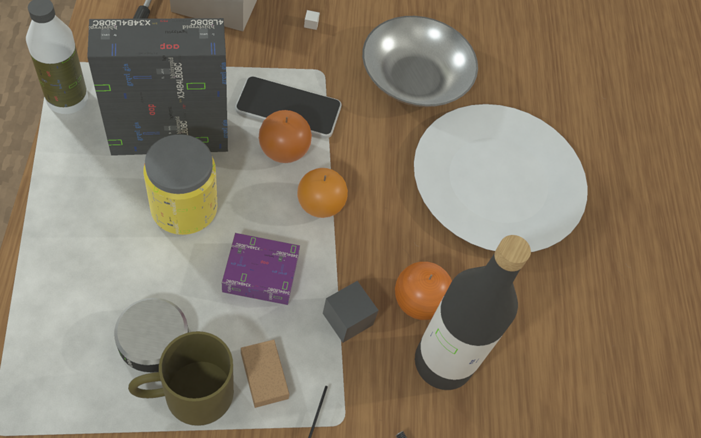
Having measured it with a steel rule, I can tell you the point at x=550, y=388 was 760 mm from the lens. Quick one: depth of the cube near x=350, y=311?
736 mm
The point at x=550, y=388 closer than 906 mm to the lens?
yes
